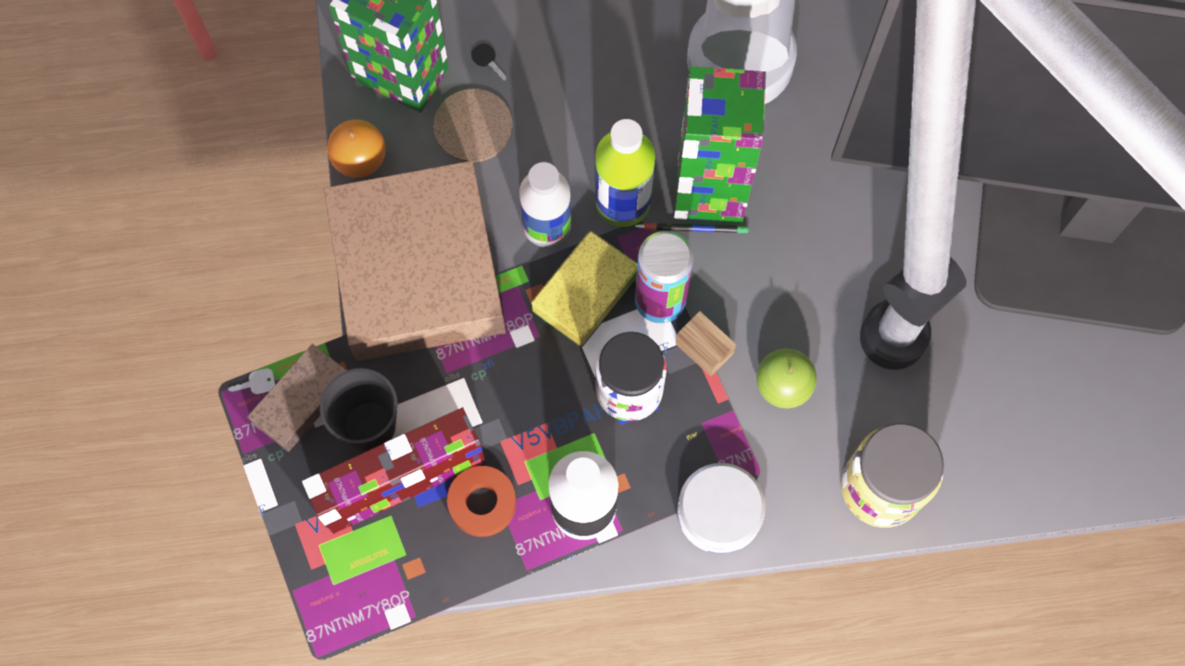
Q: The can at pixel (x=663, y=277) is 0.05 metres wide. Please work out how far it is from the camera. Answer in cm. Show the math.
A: Physical size: about 5.0 cm (as stated)
Edge pixels: (637, 273), (689, 281)
Size in pixels = sqrt((689 - 637)^2 + (281 - 273)^2) = 53 px
Focal length: about 1550 px
Distance from the camera = focal length * physical size / size in pixels = 1550 * 5.0 / 53 = 146.2 cm
